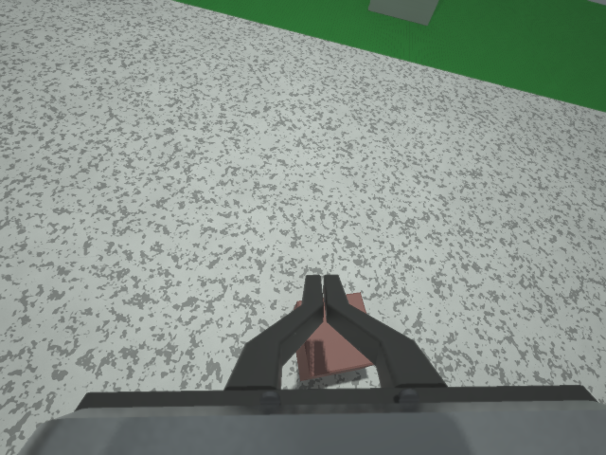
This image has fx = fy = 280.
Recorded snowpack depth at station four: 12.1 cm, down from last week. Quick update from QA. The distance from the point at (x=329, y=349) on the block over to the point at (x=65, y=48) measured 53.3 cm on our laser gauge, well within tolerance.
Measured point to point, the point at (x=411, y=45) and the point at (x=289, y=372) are 245.5 cm apart.
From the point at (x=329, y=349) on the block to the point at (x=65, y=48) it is 53.3 cm.
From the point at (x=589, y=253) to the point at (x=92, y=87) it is 65.4 cm.
